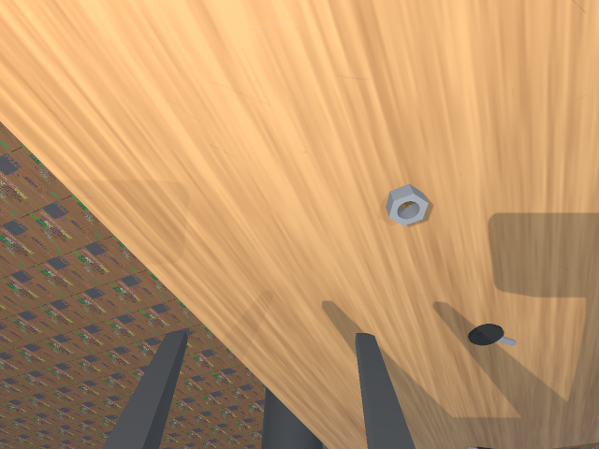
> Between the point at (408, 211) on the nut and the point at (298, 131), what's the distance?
7.9 cm
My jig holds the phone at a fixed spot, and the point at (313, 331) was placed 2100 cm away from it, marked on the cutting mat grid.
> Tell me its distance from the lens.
It looks closer to 28.3 cm, so I'd double-check that 2100 cm.
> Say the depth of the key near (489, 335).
28.1 cm
